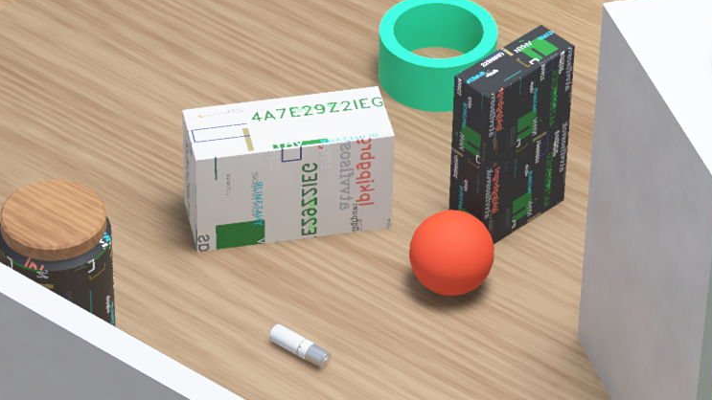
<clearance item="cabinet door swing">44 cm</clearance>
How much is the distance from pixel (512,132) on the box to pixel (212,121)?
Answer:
24 cm
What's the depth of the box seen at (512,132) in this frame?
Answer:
272 cm
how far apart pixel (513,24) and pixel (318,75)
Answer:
117 cm
